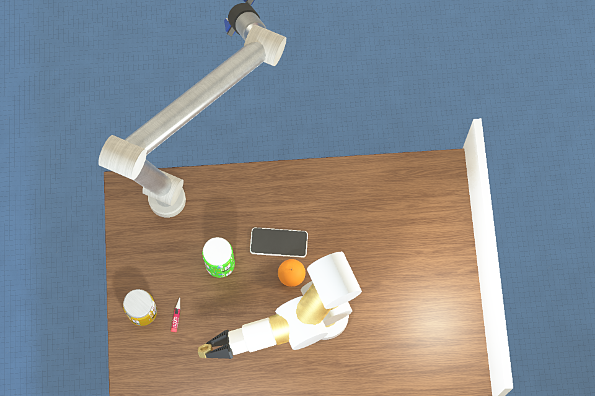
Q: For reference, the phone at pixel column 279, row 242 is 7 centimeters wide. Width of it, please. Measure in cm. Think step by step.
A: True size = 7.0 cm (as stated)
Answer: 7.0 cm
